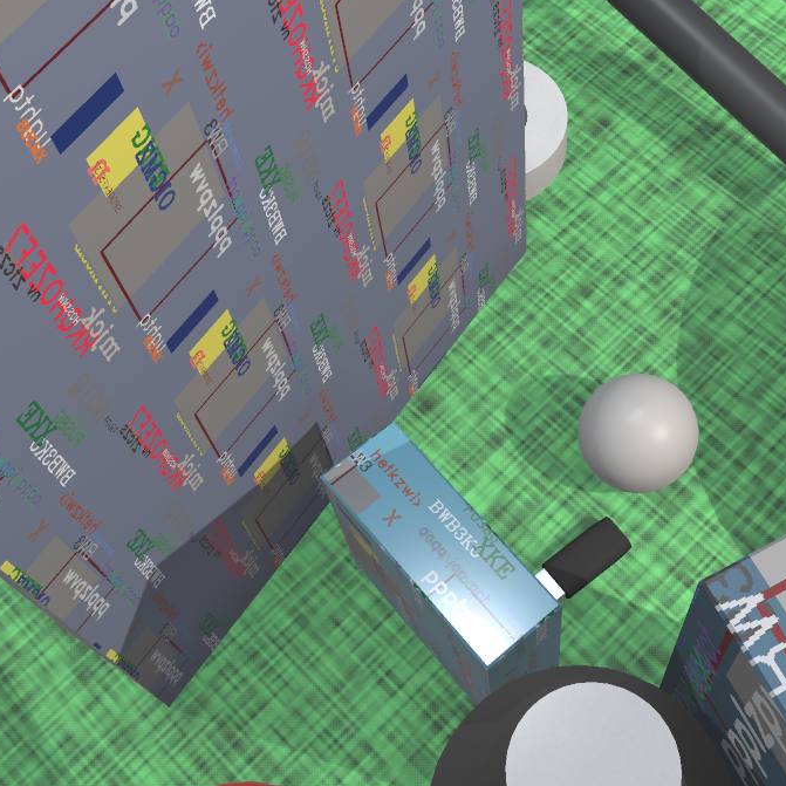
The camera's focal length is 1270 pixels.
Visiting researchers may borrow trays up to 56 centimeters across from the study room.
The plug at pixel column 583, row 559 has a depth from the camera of 44.6 centimeters.
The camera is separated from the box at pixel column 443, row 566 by 36.8 centimeters.
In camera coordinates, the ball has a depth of 43.2 centimeters.
